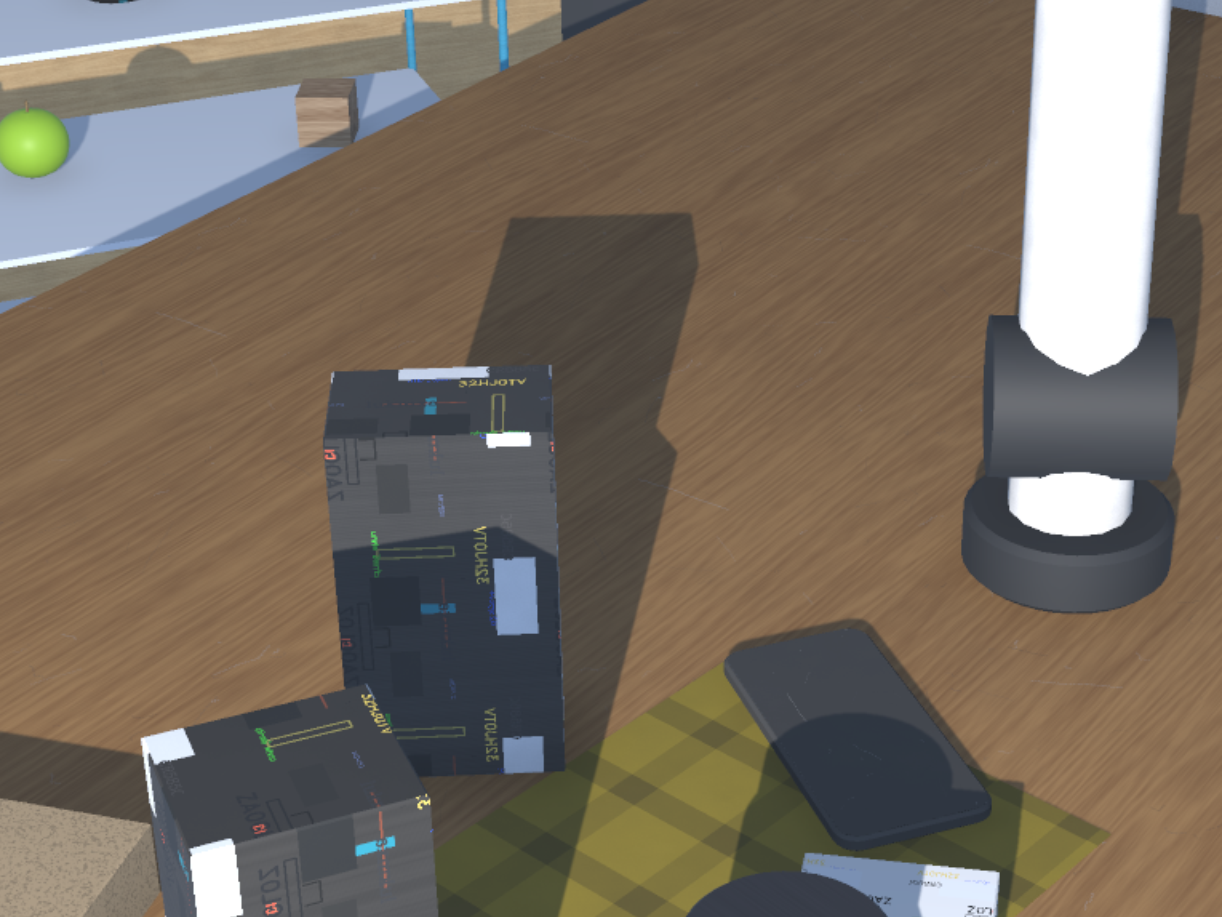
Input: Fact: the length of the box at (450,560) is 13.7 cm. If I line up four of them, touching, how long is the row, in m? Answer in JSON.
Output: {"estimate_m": 0.548}
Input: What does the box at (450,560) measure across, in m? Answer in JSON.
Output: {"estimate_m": 0.07}
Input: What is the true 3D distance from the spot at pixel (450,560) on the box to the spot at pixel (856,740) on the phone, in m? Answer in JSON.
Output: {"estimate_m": 0.153}
